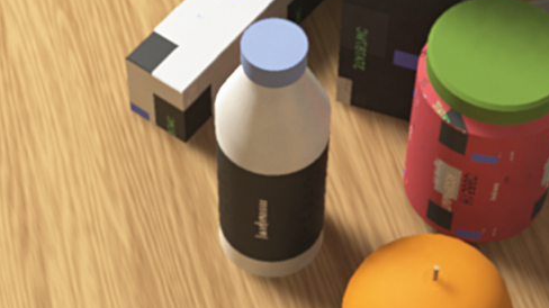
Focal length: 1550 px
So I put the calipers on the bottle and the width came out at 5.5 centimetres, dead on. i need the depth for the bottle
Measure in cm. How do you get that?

Real size ≈ 5.5 cm (given)
Endpoints: (216, 148), (327, 148)
Apparent size = 327 - 216 = 111 px
Distance = focal length * real size / apparent size = 1550 * 5.5 / 111 = 76.8 cm
